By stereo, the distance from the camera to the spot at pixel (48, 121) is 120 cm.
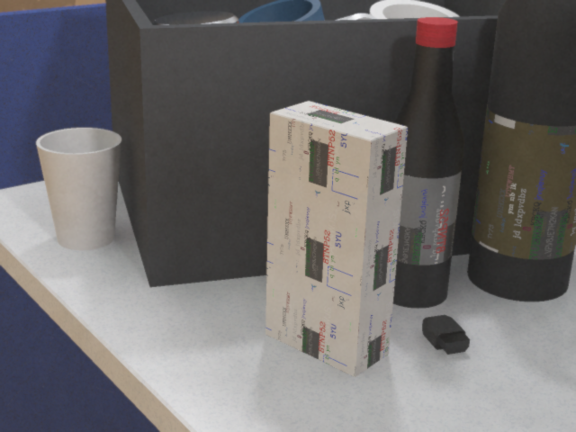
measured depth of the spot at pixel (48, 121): 120 cm
